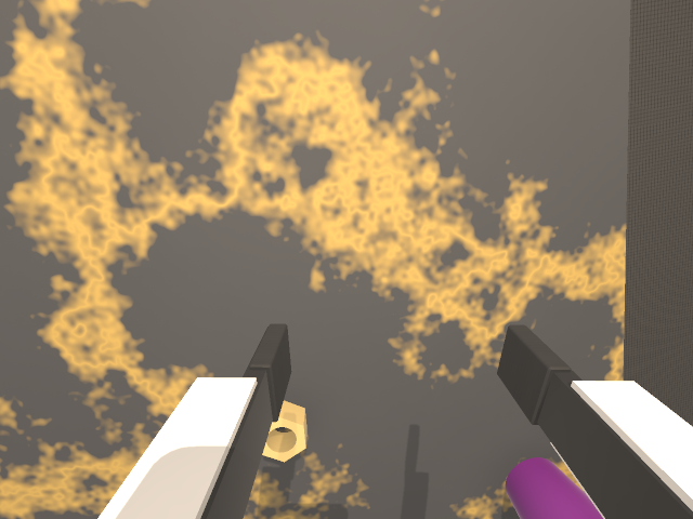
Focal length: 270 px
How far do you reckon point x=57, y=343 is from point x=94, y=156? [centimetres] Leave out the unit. 12.5
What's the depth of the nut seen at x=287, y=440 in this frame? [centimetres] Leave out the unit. 19.9
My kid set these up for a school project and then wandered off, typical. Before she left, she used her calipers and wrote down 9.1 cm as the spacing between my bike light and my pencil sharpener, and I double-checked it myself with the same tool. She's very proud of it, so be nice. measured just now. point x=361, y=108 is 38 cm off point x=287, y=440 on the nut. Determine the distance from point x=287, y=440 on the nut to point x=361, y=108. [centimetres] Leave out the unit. 38
